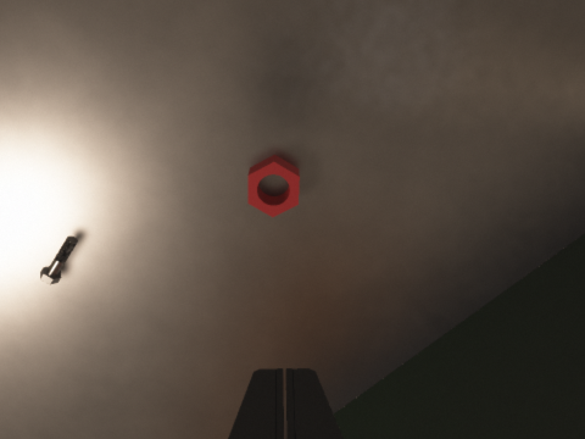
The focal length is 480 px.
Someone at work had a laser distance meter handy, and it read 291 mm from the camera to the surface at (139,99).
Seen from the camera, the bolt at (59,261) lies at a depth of 324 mm.
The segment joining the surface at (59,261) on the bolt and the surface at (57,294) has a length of 36 mm.
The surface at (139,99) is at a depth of 291 mm.
